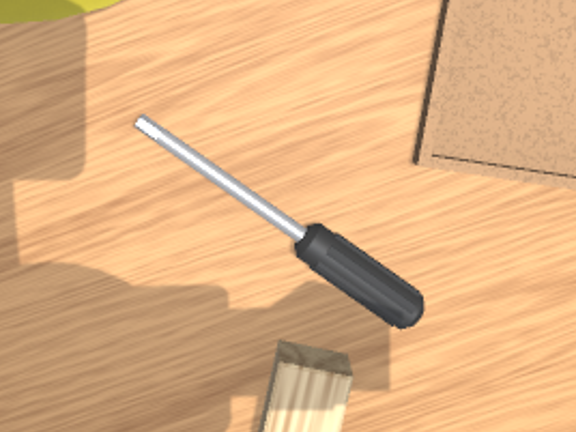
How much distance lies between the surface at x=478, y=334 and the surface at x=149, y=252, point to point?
13.6 centimetres
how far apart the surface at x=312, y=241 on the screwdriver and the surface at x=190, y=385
8.4 centimetres
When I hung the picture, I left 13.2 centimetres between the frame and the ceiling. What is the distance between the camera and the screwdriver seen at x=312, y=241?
29.2 centimetres
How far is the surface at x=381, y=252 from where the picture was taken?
31.1 centimetres
